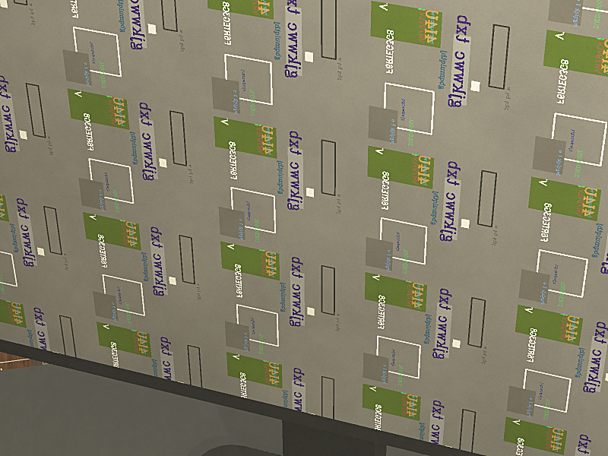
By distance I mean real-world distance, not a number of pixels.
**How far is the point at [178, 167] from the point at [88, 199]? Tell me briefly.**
~2.4 inches

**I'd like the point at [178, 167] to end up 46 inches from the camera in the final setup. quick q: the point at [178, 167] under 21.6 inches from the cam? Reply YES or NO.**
NO

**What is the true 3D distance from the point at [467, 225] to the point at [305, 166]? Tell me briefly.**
Around 3.2 inches.

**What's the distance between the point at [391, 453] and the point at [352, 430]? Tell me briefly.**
It's about 7.4 inches.

